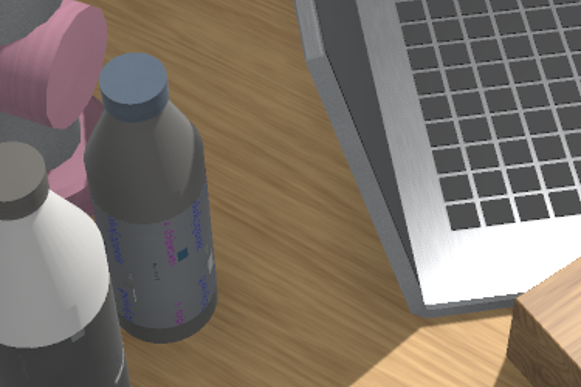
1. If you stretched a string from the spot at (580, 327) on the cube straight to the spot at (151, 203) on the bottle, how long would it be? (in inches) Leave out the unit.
8.4
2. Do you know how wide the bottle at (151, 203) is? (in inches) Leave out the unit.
2.1
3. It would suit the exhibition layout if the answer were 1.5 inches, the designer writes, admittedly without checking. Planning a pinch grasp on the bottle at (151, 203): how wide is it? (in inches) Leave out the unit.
2.1
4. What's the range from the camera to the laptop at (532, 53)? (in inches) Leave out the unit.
36.6
